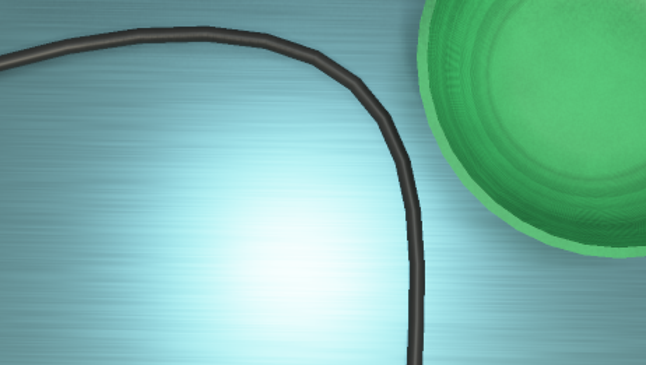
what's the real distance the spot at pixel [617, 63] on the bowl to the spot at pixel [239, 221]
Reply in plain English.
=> The 3D distance between the spot at pixel [617, 63] on the bowl and the spot at pixel [239, 221] comes to 13.1 cm.
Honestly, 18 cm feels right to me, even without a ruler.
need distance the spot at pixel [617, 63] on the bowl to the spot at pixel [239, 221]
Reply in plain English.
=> In the real scene, the spot at pixel [617, 63] on the bowl and the spot at pixel [239, 221] are separated by 13.1 cm, point to point.
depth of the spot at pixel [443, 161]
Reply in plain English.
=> Measured from the camera, the spot at pixel [443, 161] is 31.1 cm away.
